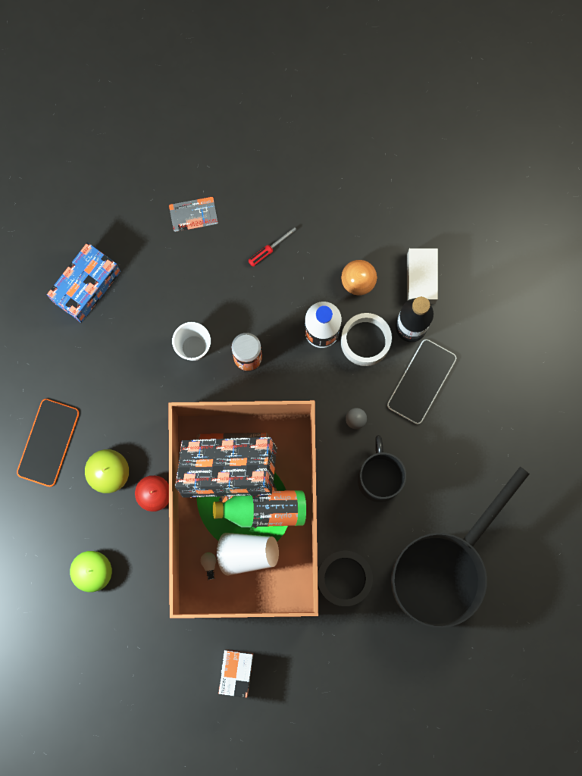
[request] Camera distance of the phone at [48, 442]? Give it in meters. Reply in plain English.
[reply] About 3.02 meters.
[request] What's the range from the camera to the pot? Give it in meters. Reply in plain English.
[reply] I'd say 3 meters.
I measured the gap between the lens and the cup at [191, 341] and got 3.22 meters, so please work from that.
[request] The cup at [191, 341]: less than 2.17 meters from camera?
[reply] no
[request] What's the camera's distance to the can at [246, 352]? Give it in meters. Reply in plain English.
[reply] The depth is 3.08 meters.
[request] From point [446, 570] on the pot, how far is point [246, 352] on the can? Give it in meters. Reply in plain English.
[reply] 0.58 meters
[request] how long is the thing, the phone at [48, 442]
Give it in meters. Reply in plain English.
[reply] 0.16 meters end to end.
